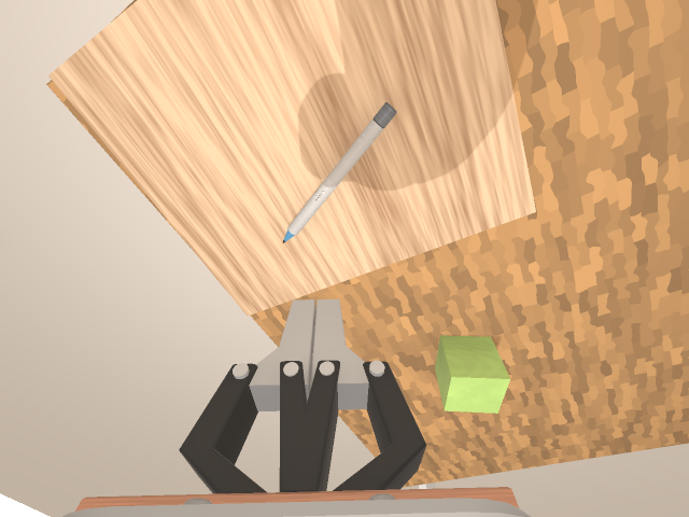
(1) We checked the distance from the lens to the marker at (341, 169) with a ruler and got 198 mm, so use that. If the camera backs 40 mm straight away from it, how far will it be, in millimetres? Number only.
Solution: 238
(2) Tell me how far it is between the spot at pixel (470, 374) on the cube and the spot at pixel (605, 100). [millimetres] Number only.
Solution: 204
